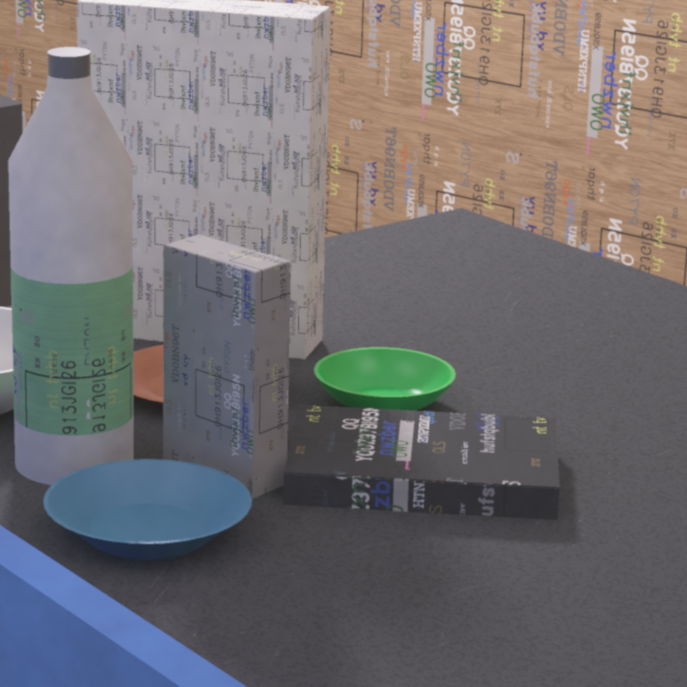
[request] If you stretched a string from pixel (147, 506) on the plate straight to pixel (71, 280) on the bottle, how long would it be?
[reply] roughly 17 centimetres
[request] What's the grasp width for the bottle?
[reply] roughly 9 centimetres
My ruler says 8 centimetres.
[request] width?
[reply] 8 centimetres
